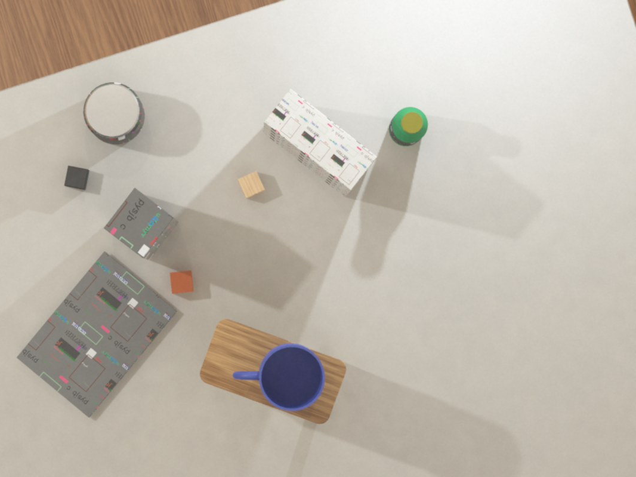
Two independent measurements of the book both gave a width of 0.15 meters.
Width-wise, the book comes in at 0.15 meters.
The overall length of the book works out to 0.22 meters.
